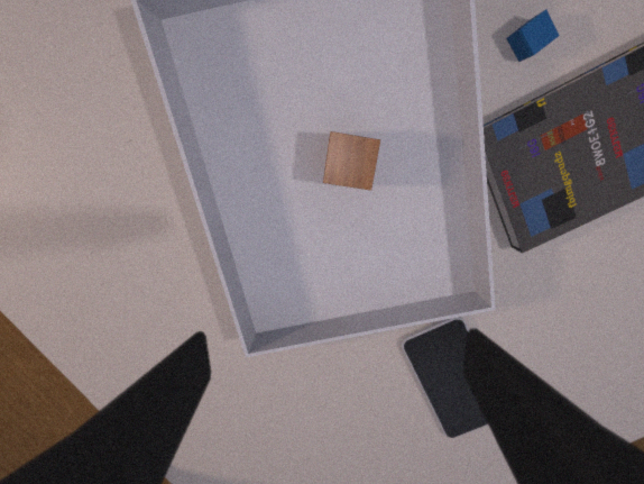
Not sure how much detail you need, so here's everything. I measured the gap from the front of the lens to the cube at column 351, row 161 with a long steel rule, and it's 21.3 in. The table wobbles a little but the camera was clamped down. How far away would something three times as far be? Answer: 63.9 in.
